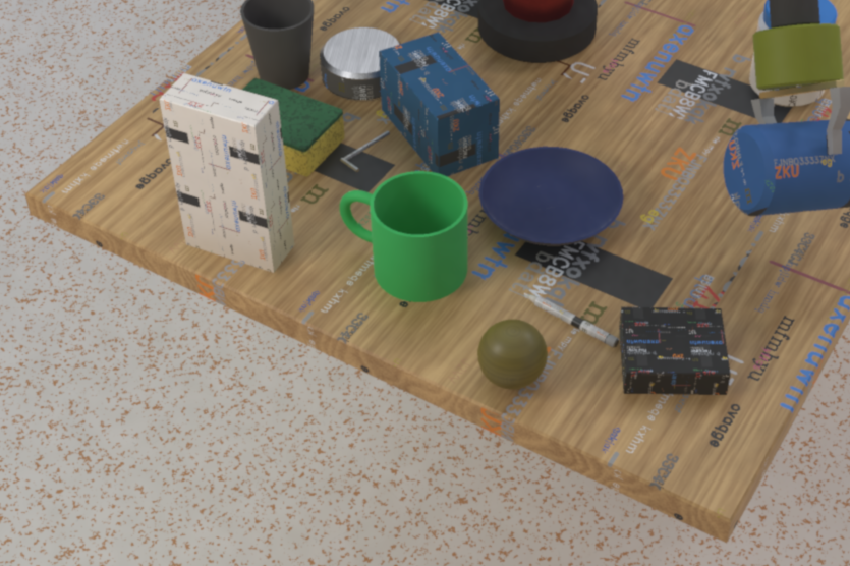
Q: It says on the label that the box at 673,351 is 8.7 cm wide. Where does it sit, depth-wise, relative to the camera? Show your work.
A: Real size ≈ 8.7 cm (your figure)
Endpoints: (621, 351), (727, 351)
Apparent size = 727 - 621 = 106 px
Focal length ≈ 1450 px
Depth = focal length * real size / apparent size = 1450 * 8.7 / 106 = 119.0 cm
